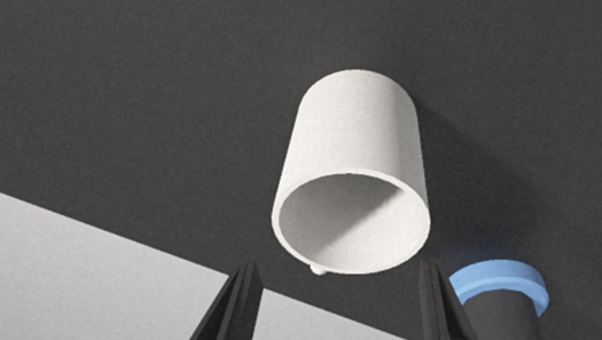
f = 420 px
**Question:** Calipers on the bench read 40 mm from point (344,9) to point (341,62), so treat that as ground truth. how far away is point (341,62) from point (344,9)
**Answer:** 40 mm

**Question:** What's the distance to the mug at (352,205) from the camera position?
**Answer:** 347 mm

